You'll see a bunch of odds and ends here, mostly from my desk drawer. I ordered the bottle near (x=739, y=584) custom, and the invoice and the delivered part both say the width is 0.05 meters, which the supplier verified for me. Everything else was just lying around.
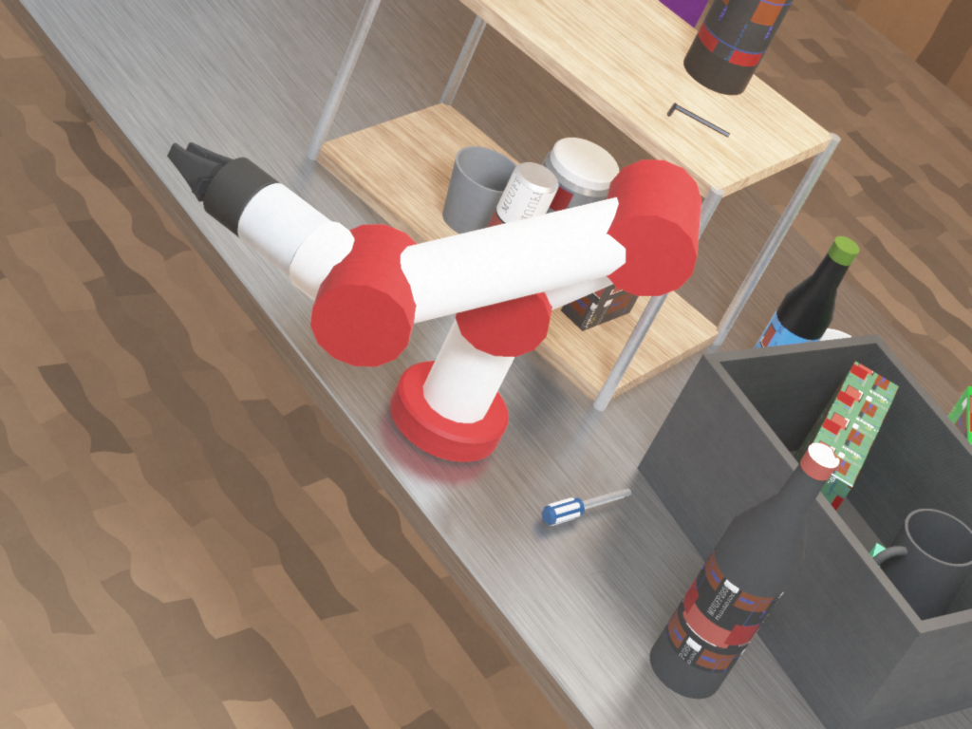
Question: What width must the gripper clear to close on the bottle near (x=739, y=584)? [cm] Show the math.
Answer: Actual size ~ 5.0 cm (as stated)
Answer: 5.0 cm
